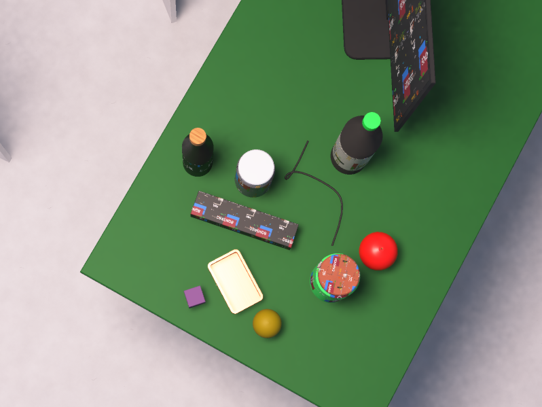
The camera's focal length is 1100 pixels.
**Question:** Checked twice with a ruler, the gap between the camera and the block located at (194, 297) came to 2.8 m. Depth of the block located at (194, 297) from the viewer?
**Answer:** 2.8 m

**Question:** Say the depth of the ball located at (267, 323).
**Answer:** 2.77 m

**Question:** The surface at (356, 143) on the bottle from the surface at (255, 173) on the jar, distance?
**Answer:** 0.27 m

